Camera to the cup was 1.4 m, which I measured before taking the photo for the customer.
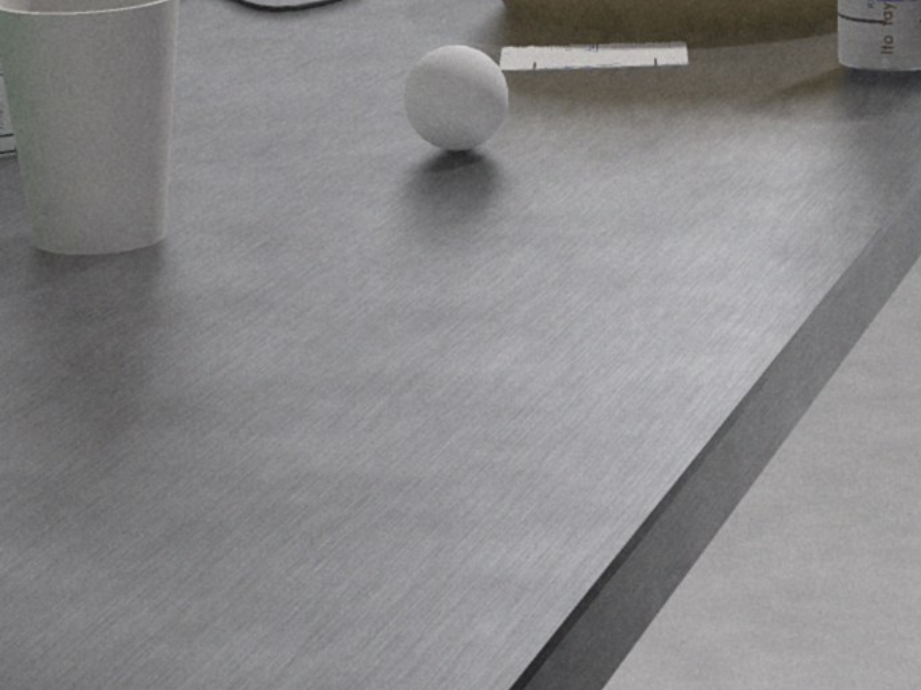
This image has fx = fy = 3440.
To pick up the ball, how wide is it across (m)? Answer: 0.05
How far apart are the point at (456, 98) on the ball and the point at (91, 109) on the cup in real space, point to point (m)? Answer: 0.22
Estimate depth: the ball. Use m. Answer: 1.56
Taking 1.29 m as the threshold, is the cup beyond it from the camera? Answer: yep
